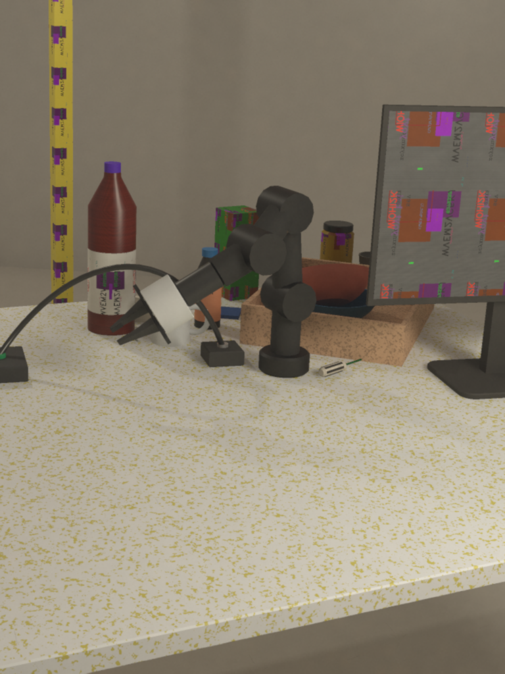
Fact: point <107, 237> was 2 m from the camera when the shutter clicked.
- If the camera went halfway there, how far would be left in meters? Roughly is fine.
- 1 m
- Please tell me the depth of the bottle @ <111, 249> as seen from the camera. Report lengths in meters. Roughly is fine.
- 2 m
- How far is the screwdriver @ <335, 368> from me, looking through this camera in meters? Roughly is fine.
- 1.9 m
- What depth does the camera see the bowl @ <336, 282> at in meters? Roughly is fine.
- 2.1 m
